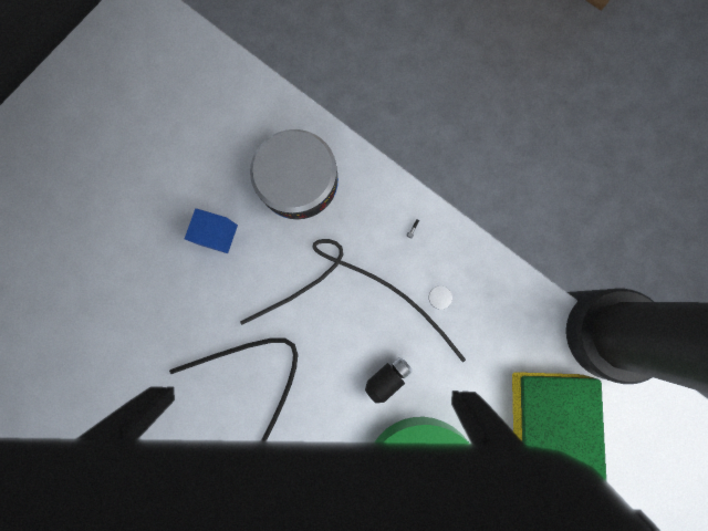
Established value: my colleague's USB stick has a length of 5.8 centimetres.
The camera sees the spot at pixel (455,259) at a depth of 36.1 centimetres.
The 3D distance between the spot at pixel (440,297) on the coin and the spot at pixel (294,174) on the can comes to 18.9 centimetres.
